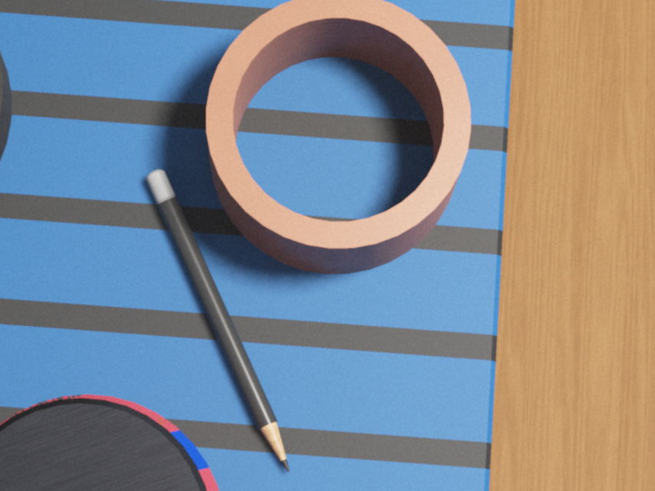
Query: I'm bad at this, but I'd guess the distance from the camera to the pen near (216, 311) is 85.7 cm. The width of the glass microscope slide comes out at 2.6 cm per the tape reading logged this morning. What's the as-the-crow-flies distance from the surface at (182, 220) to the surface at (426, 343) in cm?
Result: 10.3
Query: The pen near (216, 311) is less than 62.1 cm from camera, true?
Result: no
